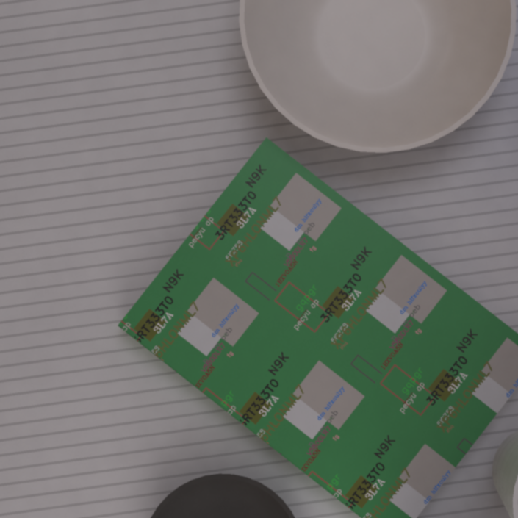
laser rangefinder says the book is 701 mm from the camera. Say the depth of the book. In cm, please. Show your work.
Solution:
Distance from the camera = 70.1 cm (from the question)
So the depth is 70.1 cm.
